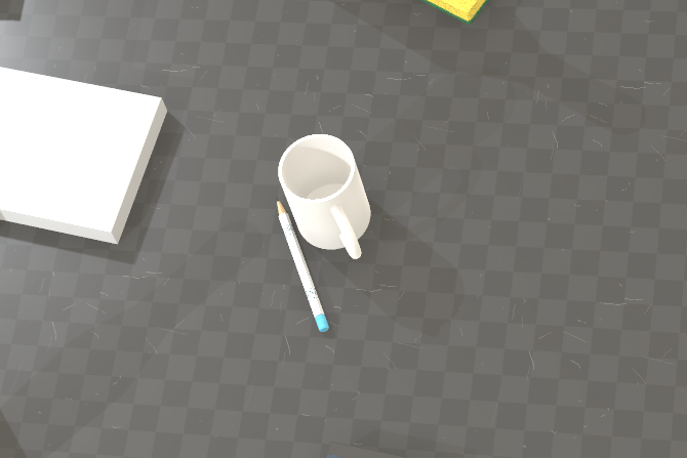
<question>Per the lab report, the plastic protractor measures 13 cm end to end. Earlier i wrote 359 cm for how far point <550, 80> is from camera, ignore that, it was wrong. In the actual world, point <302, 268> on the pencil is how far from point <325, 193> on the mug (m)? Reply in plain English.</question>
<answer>About 0.08 meters apart.</answer>
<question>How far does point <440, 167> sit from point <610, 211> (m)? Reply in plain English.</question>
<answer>~0.16 meters</answer>
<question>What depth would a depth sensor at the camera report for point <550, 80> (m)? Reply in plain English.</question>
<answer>2.17 meters, roughly.</answer>
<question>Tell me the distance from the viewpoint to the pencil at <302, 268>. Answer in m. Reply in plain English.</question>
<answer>2.11 meters.</answer>
